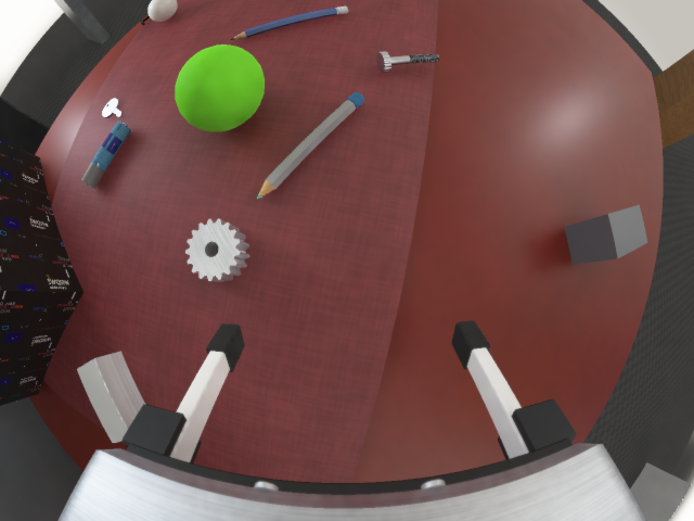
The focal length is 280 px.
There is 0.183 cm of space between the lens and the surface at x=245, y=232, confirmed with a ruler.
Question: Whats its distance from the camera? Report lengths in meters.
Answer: About 0.183 meters, going by the photo. Is 0.183 cm a typo?

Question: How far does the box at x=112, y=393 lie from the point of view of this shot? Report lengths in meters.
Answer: ~0.138 meters.

